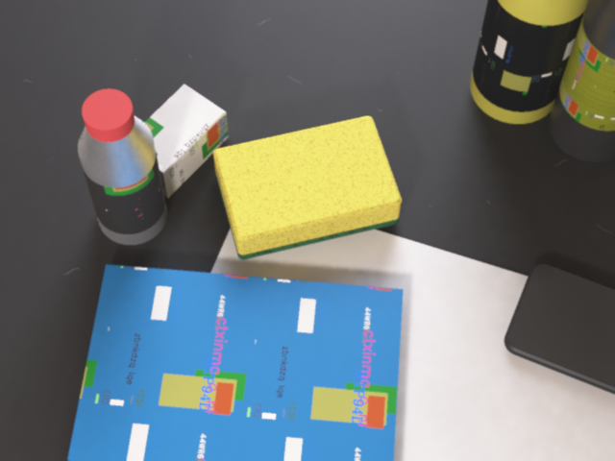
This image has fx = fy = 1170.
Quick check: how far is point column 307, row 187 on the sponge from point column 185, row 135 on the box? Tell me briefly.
9 centimeters
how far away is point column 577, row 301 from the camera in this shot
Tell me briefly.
Approximately 77 centimeters.
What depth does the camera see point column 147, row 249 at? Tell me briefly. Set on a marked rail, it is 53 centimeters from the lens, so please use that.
That's 53 centimeters.
